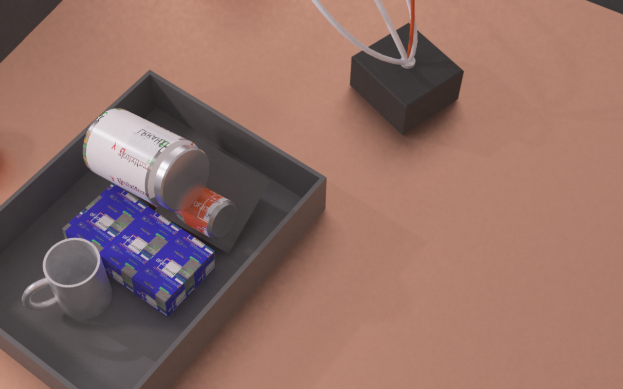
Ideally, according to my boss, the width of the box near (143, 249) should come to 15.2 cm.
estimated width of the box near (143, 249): 9.9 cm.
